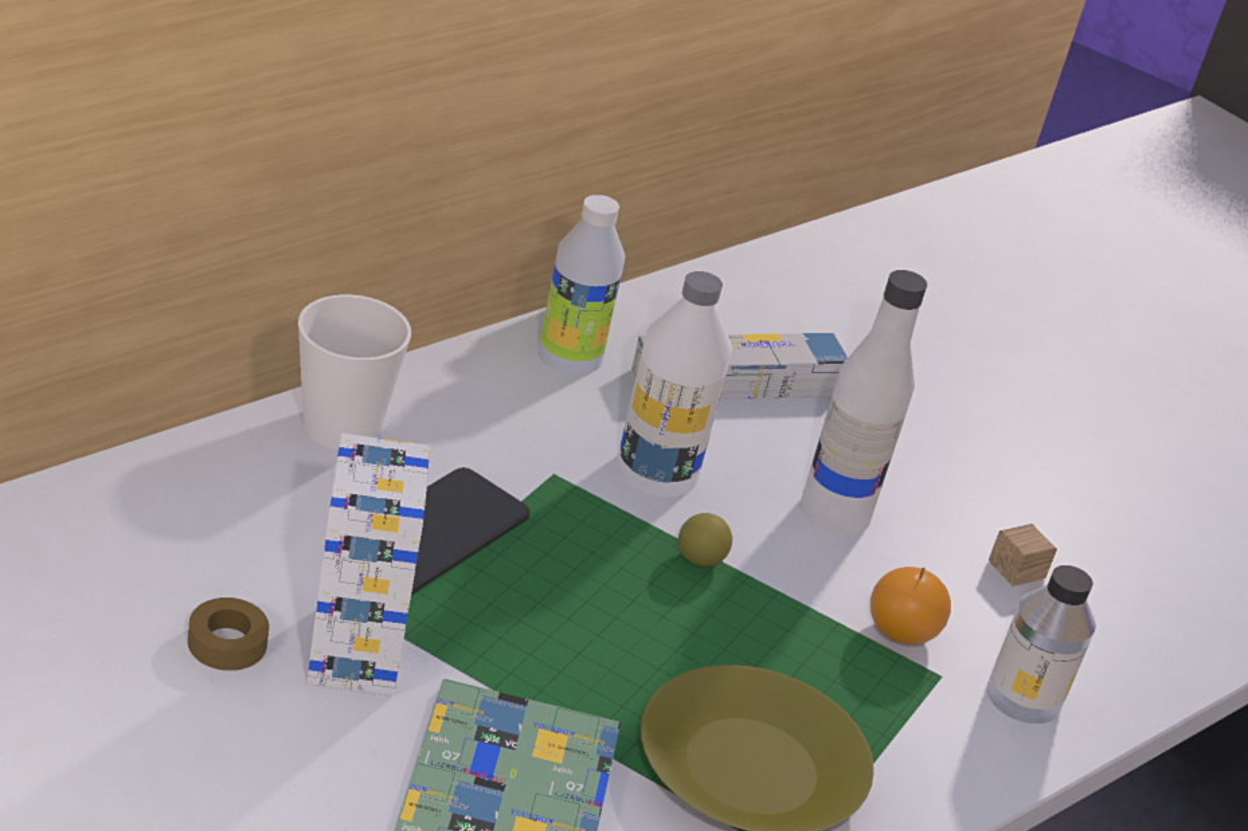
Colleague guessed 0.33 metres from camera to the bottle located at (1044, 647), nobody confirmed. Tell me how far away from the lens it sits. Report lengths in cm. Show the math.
Real size ≈ 5.6 cm
Edge pixels: (1010, 628), (1083, 658)
Size in pixels = √((1083 − 1010)² + (658 − 628)²) = 79 px
Focal length ≈ 2200 px
Distance from the camera = focal length × real size ÷ size in pixels = 2200 × 5.6 ÷ 79 = 155.9 cm
